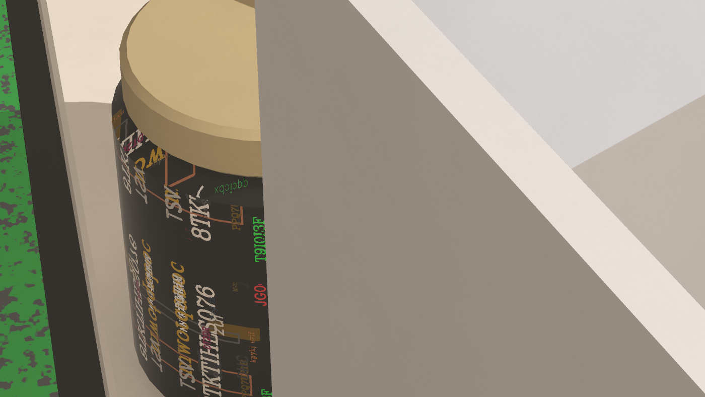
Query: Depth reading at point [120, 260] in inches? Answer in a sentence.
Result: The range from the camera to point [120, 260] is 25.2 in.
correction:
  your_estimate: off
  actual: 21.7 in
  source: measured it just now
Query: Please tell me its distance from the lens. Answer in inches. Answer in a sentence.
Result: In camera coordinates, point [120, 260] has a depth of 21.7 in.
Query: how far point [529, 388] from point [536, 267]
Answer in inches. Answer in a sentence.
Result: A straight line from point [529, 388] to point [536, 267] would be 0.9 in long.
